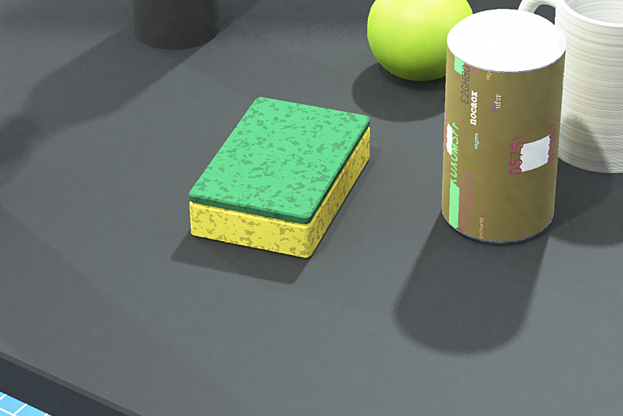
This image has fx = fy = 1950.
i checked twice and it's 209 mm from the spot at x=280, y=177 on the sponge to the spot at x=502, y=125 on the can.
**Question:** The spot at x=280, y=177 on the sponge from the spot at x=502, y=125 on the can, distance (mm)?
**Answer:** 209

